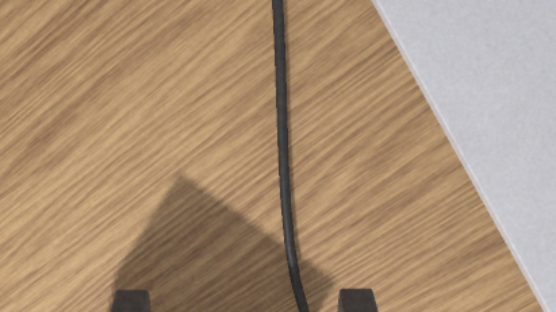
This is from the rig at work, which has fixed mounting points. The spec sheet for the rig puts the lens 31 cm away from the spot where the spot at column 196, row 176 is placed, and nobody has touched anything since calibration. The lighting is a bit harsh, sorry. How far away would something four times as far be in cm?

124 cm

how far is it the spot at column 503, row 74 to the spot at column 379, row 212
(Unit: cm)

~9.5 cm

